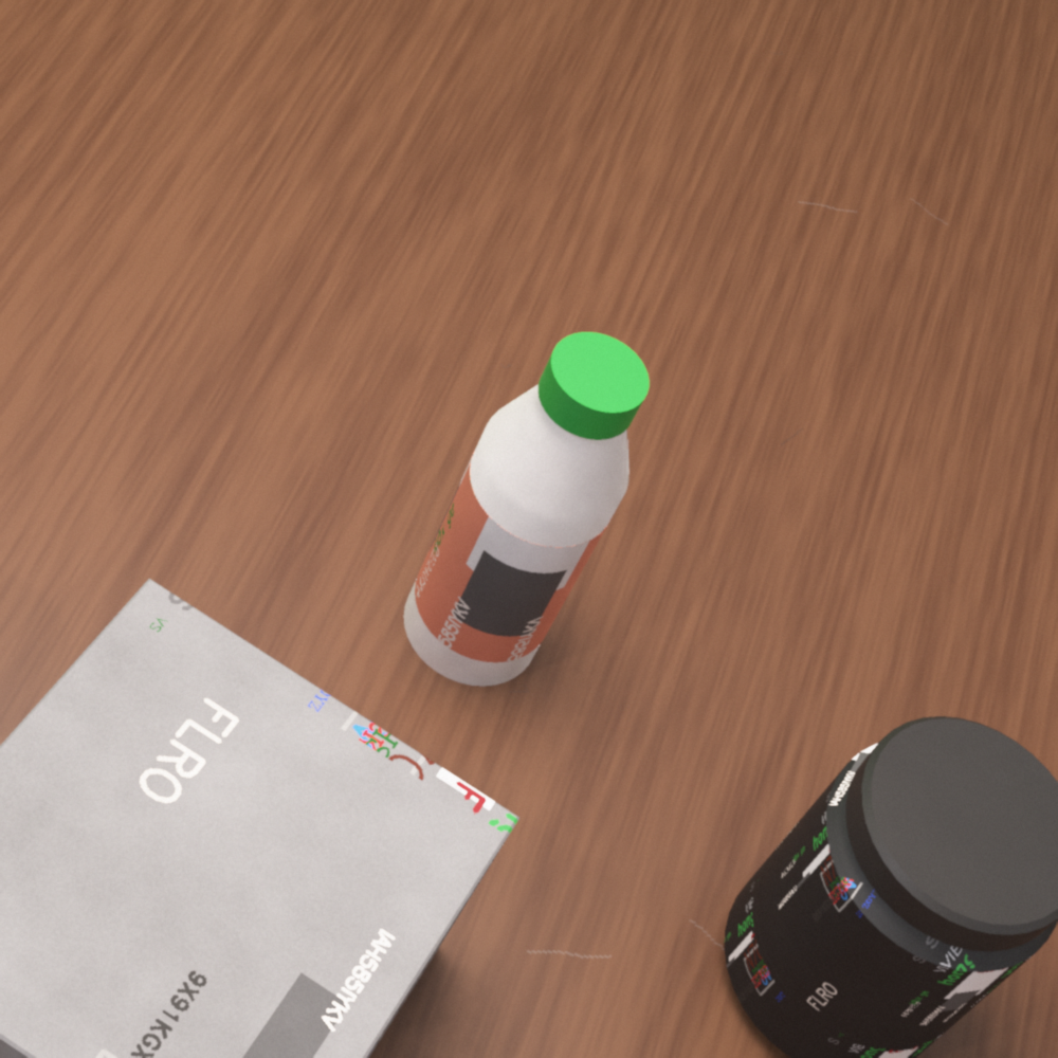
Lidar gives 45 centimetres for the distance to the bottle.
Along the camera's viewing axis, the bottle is 45 centimetres out.
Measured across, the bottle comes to 3.3 centimetres.
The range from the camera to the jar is 41.5 centimetres.
